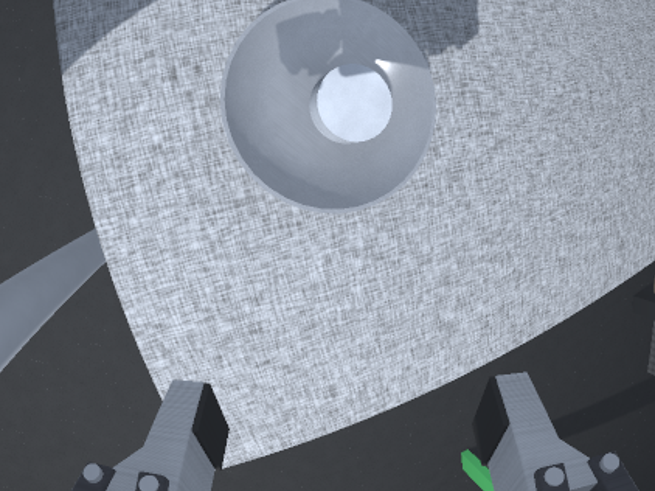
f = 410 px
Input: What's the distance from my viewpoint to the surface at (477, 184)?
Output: 14 inches
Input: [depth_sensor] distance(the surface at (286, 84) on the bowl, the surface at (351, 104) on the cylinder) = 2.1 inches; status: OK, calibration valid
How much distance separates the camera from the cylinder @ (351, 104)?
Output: 11.4 inches
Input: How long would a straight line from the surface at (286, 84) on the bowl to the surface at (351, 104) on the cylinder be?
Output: 2.1 inches
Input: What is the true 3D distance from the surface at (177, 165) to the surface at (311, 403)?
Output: 9.2 inches
